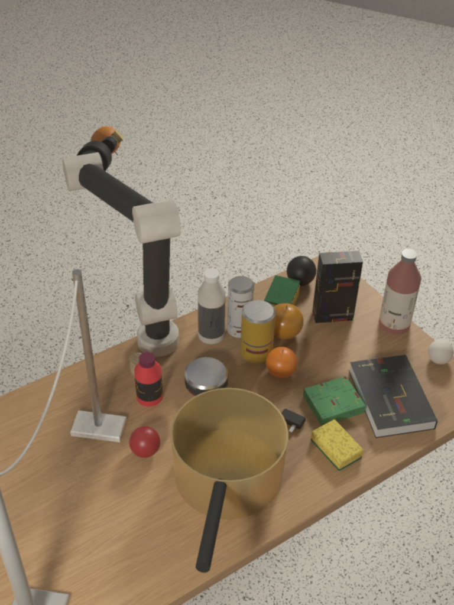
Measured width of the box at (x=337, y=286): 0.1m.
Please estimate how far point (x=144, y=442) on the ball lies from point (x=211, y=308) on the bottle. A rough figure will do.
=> 0.4m
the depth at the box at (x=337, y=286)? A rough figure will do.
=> 1.9m
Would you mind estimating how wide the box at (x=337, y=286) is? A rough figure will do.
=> 0.1m
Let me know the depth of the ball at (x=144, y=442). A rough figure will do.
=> 1.6m
